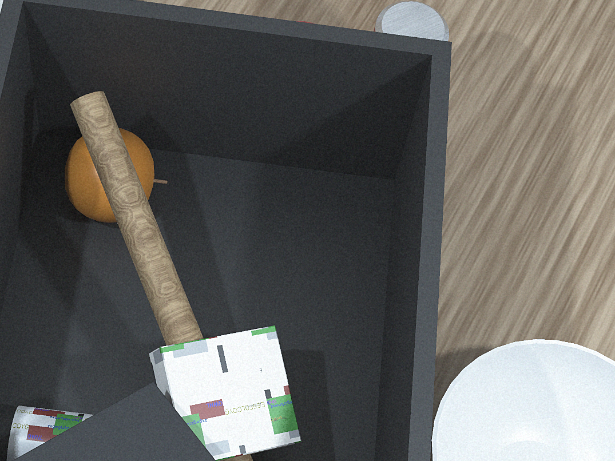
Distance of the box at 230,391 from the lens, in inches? The depth of the box at 230,391 is 36.7 in.
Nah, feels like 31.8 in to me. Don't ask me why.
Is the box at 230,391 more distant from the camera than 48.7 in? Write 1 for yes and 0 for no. 0
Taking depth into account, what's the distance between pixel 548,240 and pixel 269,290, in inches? In the real scene, pixel 548,240 and pixel 269,290 are separated by 8.7 in, point to point.
